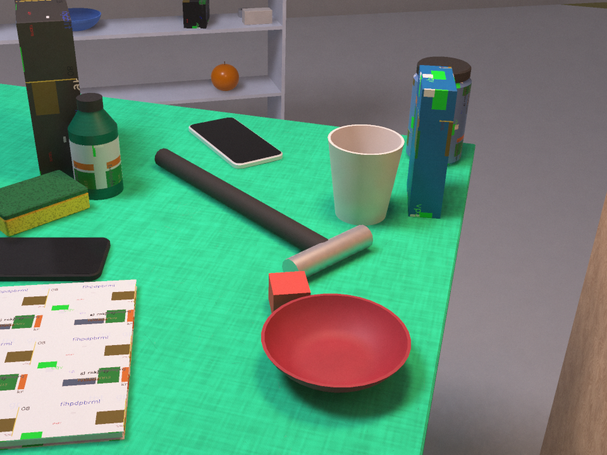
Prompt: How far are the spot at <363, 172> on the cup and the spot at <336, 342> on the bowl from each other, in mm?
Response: Approximately 228 mm

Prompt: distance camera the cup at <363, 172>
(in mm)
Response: Approximately 848 mm

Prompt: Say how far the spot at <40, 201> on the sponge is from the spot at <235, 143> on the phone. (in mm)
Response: Approximately 303 mm

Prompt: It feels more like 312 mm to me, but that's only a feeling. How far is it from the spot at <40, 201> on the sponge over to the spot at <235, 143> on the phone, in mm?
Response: Approximately 303 mm

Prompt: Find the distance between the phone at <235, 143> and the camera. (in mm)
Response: Approximately 1070 mm

